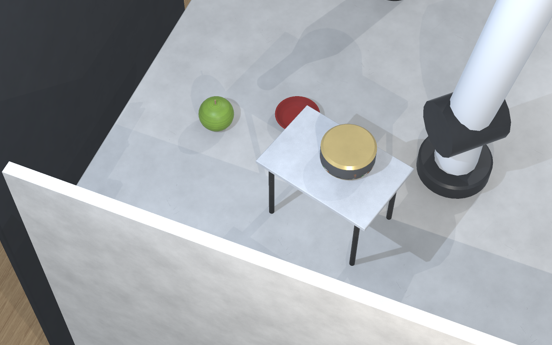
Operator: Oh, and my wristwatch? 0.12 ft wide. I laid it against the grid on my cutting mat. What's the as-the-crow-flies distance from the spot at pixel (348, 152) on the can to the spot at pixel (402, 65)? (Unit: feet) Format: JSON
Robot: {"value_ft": 1.3}
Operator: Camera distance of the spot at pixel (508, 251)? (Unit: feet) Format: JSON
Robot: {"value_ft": 5.2}
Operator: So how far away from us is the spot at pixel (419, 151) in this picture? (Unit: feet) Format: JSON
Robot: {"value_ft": 5.4}
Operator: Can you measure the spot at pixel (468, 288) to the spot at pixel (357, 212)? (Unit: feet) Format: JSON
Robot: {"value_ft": 0.8}
